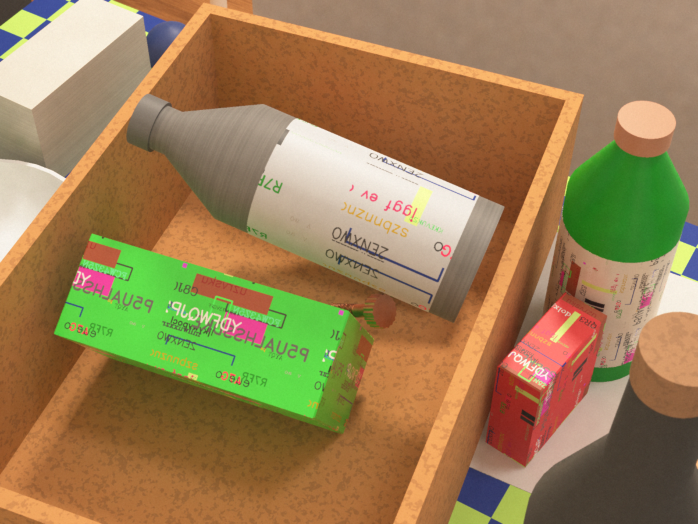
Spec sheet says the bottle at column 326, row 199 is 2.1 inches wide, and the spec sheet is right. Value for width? Based on your figure, 2.1 inches.
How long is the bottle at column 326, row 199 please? 6.4 inches end to end.
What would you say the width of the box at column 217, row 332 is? 1.9 inches wide.
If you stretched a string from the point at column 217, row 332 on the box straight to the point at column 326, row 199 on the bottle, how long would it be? I get 2.9 inches.
